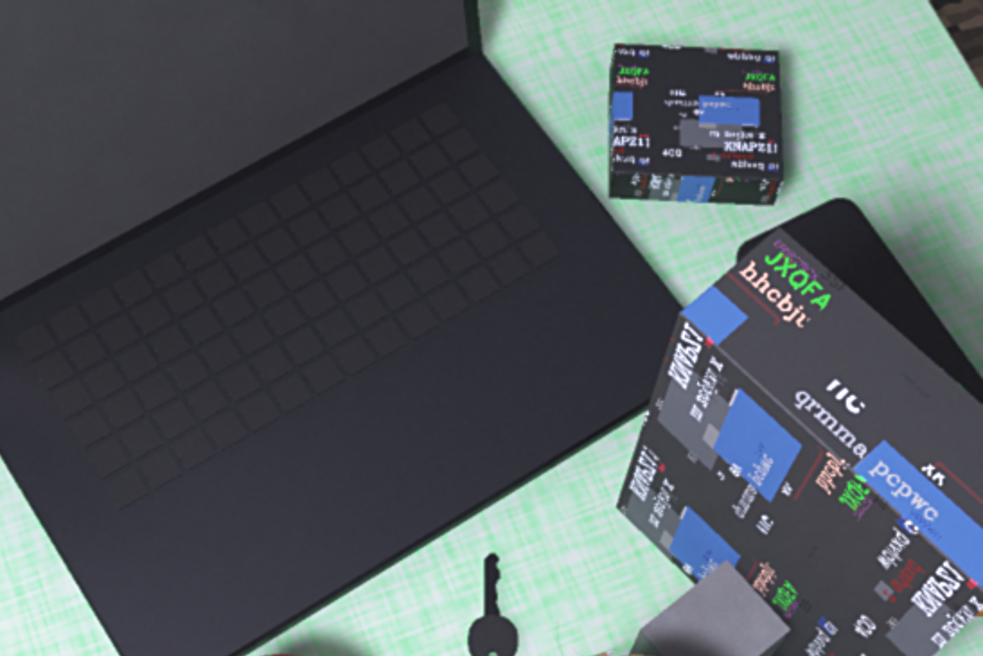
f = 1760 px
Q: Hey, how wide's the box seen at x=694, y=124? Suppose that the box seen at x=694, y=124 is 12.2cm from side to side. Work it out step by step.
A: Actual size ~ 12.2 cm, as given
So the width is 12.2 cm.
